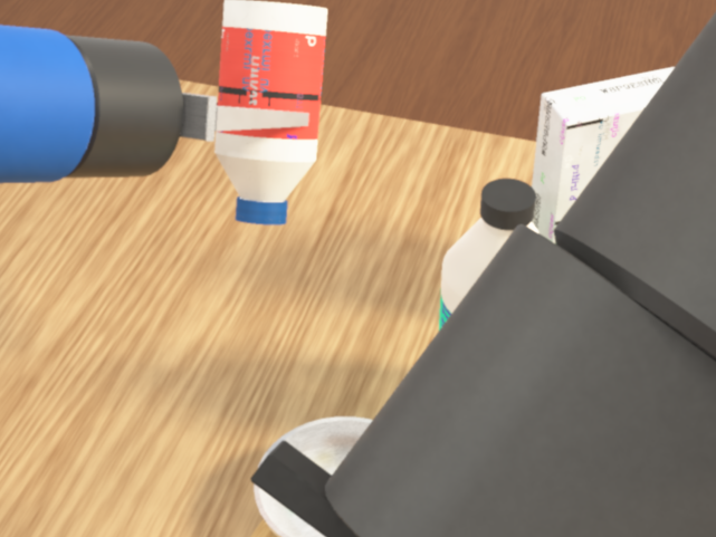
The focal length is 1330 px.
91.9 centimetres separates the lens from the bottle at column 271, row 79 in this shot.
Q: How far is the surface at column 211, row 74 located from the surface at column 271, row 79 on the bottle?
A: 262.4 centimetres
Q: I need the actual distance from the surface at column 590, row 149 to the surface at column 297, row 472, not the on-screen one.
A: 73.8 centimetres
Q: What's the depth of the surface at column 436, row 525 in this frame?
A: 26.9 centimetres
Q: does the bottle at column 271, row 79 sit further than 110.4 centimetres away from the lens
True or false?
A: false
